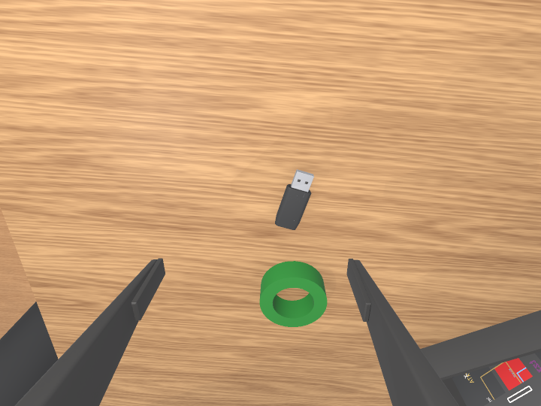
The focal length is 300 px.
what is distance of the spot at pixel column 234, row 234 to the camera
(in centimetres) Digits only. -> 22.9
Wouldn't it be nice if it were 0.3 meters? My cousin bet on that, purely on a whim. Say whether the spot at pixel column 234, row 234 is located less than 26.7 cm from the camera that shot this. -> Yes.
